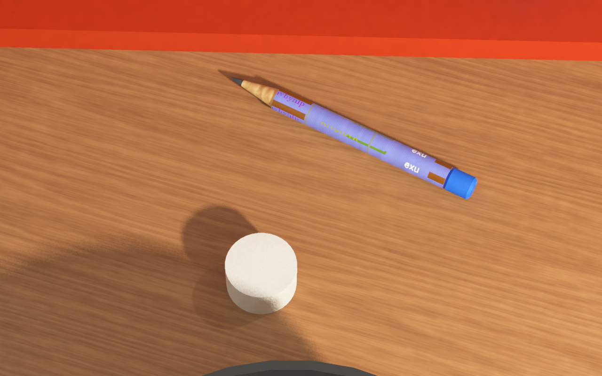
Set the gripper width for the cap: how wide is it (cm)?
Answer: about 2.4 centimeters
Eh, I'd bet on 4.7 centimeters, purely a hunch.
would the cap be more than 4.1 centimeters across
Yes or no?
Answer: no
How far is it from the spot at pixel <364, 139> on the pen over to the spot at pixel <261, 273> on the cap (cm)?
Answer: about 6.9 centimeters
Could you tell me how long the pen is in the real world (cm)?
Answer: about 10.3 centimeters
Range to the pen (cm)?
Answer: about 45.2 centimeters
